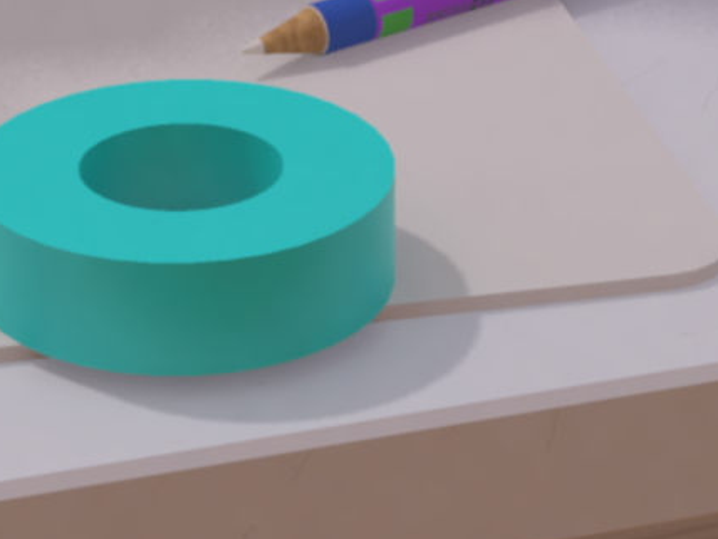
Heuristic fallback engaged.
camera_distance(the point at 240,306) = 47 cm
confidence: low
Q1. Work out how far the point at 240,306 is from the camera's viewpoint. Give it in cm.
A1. 57.2

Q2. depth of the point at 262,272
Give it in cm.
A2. 57.1

